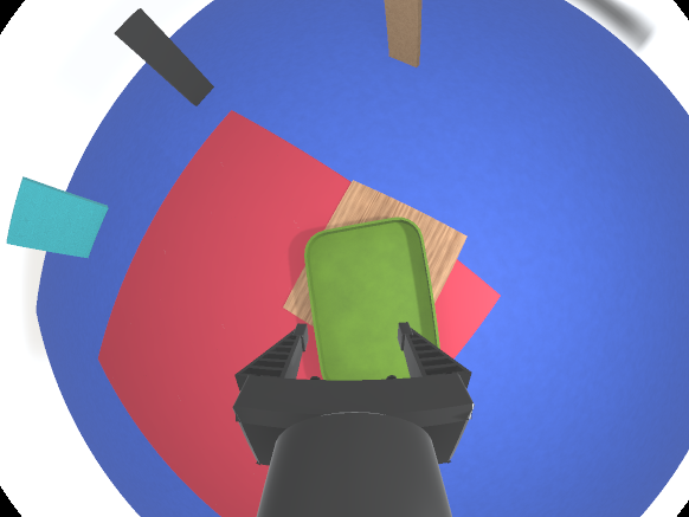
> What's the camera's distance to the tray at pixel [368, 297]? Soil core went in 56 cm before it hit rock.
42.2 cm
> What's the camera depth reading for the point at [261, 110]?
154 cm
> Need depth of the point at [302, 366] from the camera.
43.3 cm
